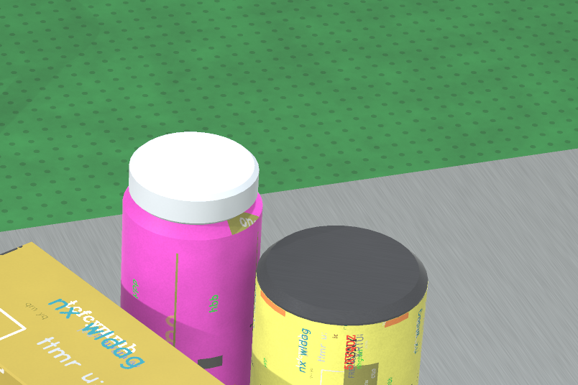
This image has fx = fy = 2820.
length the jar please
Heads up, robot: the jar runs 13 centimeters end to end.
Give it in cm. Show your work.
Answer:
Actual size = 13.0 cm (your figure)
So the length is 13.0 cm.
